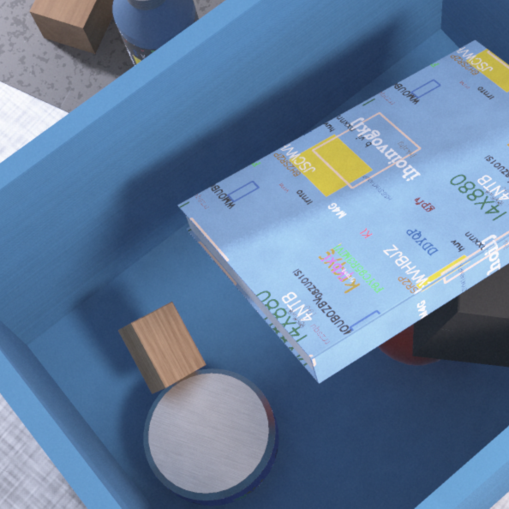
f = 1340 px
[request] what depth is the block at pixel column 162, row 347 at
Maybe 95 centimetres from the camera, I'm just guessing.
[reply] I'd estimate 85.3 centimetres.
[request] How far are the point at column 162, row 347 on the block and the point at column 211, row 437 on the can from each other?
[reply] Roughly 6.6 centimetres.
